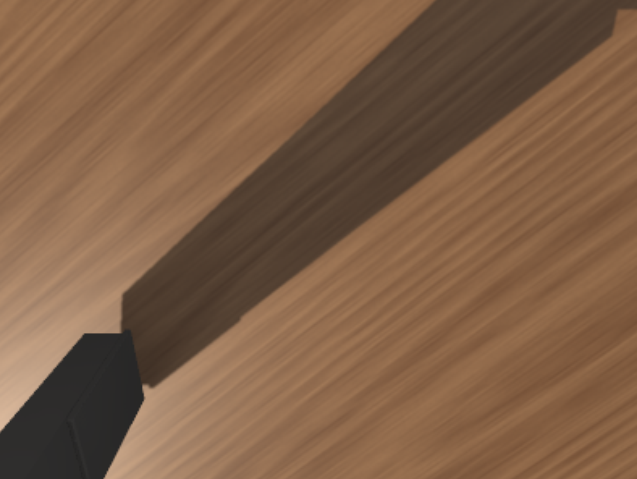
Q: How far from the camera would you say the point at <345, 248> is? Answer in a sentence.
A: The scene depth at the point at <345, 248> is 9.9 centimetres.
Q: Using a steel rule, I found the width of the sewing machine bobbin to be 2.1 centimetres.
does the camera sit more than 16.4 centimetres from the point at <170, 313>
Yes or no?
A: No.
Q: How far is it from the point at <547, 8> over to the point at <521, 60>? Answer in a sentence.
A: The straight-line distance between the point at <547, 8> and the point at <521, 60> is 0.9 centimetres.
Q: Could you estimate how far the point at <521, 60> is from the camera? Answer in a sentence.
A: In camera coordinates, the point at <521, 60> has a depth of 8.7 centimetres.
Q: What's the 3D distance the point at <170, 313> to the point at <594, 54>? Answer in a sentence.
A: From the point at <170, 313> to the point at <594, 54> it is 8.4 centimetres.
